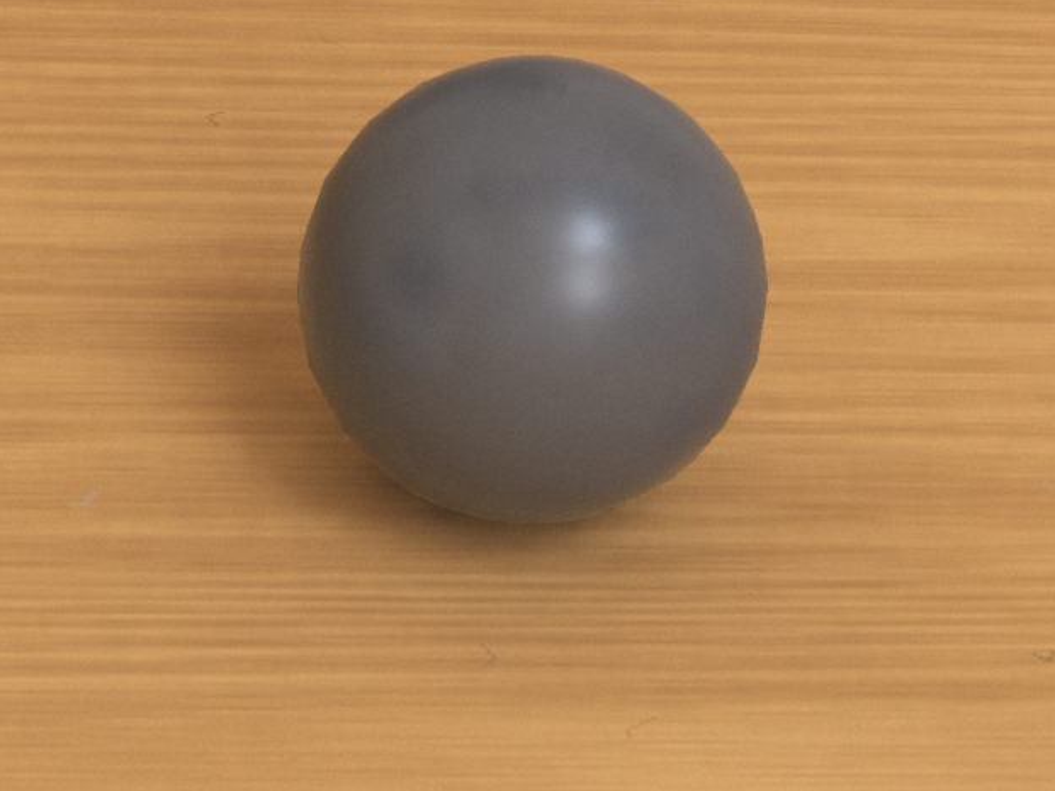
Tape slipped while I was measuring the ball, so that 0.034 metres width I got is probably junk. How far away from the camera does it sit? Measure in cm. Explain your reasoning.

Actual size ≈ 4.2 cm
Endpoints: (323, 393), (741, 185)
Size in the image = √((741 − 323)² + (393 − 185)²) = 467 px
Focal length ≈ 4240 px
Distance = focal length × actual size / size in the image = 4240 × 4.2 / 467 = 38.1 cm
